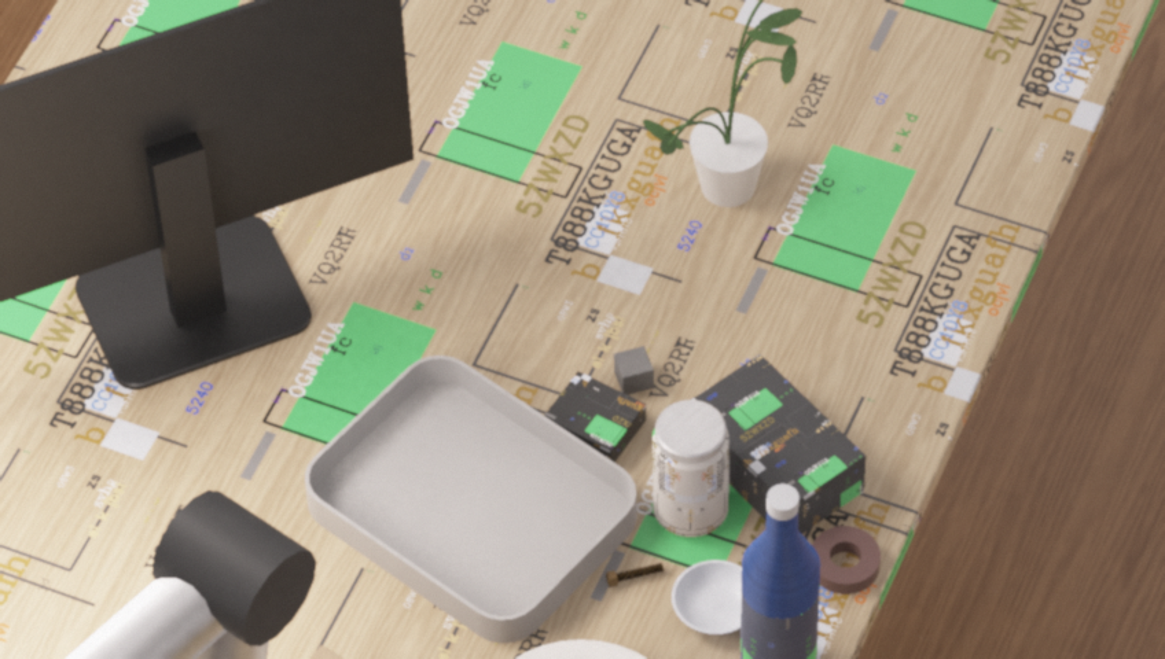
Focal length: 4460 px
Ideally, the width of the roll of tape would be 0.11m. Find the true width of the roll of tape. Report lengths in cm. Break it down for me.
Distance ≈ 448.9 cm
Edge pixels: (820, 565), (880, 552)
Size in the image = sqrt((880 - 820)^2 + (565 - 552)^2) = 61 px
Real size = distance * size in the image / focal length = 448.9 * 61 / 4460 = 6.1 cm
